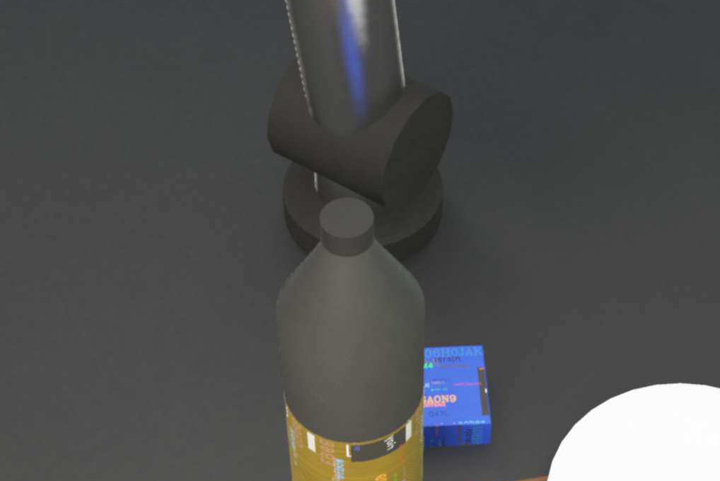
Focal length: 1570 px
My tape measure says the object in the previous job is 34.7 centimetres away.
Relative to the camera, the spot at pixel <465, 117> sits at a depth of 136.1 centimetres.
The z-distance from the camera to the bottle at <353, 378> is 90.9 centimetres.
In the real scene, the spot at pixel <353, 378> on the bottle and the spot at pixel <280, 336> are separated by 5.2 centimetres, point to point.
